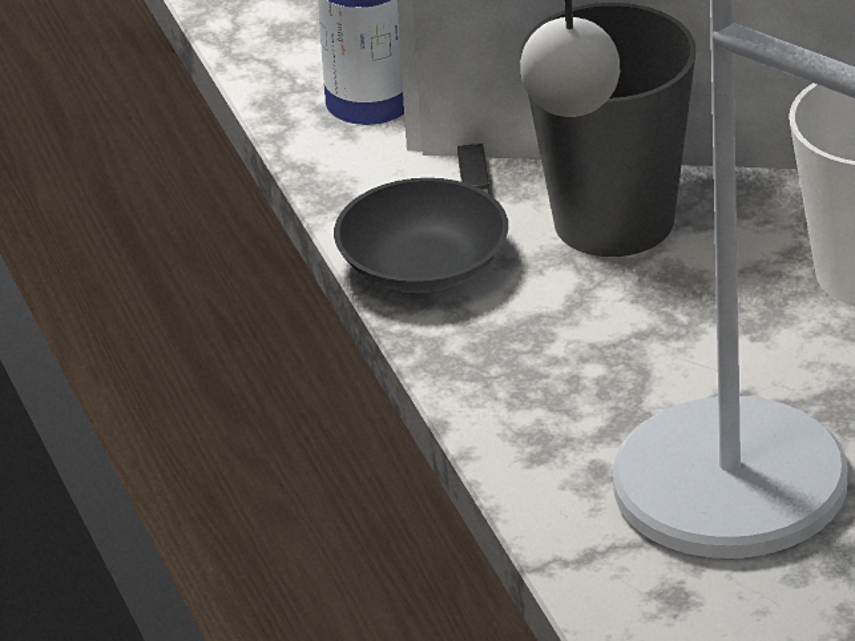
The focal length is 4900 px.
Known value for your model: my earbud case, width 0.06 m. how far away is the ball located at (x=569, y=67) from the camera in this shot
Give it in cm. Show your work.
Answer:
Physical span: about 4.2 cm
Opposite edges: (520, 67), (618, 67)
Apparent span = 618 - 520 = 98 px
Depth = focal length * physical span / apparent span = 4900 * 4.2 / 98 = 210.0 cm
